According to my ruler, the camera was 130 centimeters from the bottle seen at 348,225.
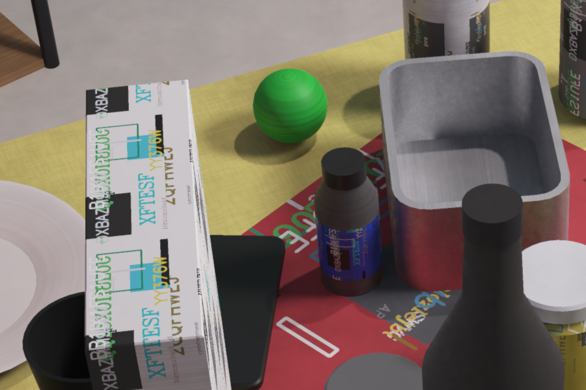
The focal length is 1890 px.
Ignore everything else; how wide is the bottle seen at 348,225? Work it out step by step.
Distance ≈ 130.0 cm (as stated)
Opposite edges: (316, 224), (379, 219)
Size in pixels = √((379 − 316)² + (224 − 219)²) = 63 px
Physical size = distance × size in pixels / focal length = 130.0 × 63 / 1890 = 4.3 cm
